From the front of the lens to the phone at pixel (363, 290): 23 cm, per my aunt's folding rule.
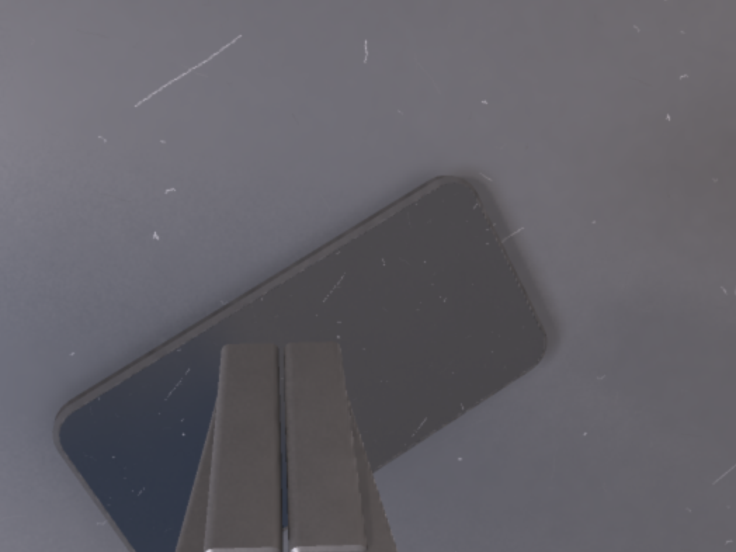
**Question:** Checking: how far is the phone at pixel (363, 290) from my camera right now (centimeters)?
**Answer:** 23 cm.

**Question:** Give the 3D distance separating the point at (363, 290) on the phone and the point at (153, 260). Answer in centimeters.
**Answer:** About 6.2 cm.

